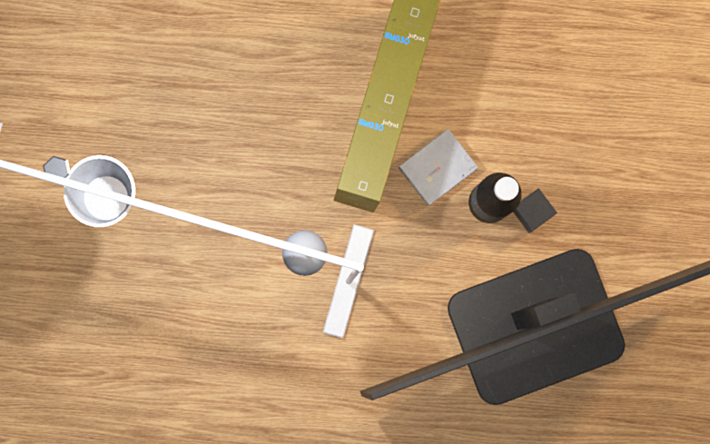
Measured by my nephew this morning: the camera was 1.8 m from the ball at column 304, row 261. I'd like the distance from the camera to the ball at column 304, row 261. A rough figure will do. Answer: 1.8 m
